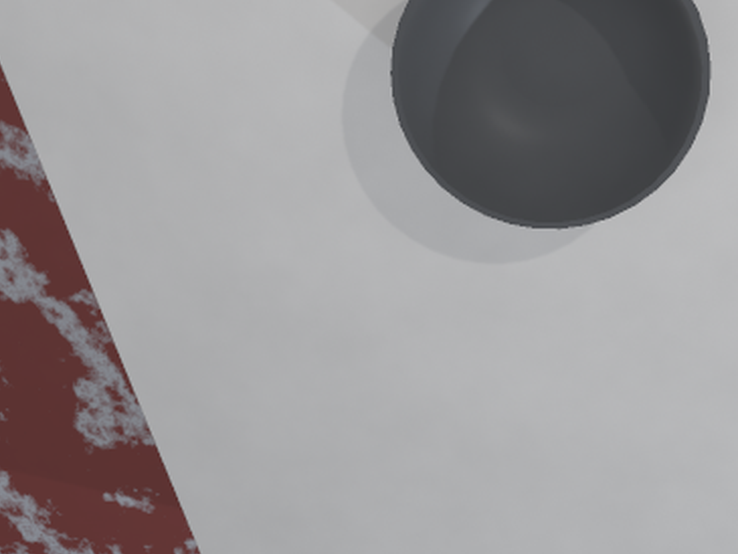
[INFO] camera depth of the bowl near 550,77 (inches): 16.3
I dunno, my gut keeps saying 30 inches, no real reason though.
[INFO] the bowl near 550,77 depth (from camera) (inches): 16.3
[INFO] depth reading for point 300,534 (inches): 23.1
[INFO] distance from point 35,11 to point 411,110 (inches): 7.7
